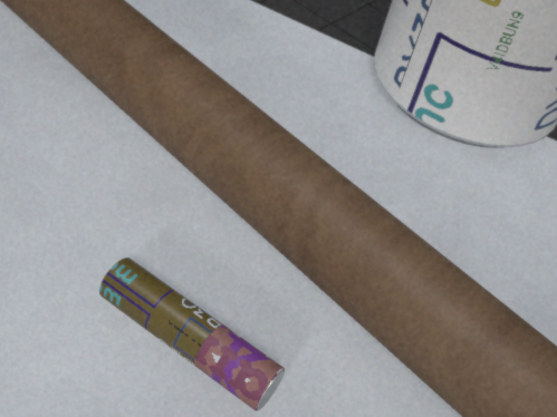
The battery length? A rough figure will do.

4 cm

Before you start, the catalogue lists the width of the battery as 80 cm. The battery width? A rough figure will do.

I think there's been a mix-up: it looks like 1 cm, not 80 cm.

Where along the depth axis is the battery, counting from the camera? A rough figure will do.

16 cm

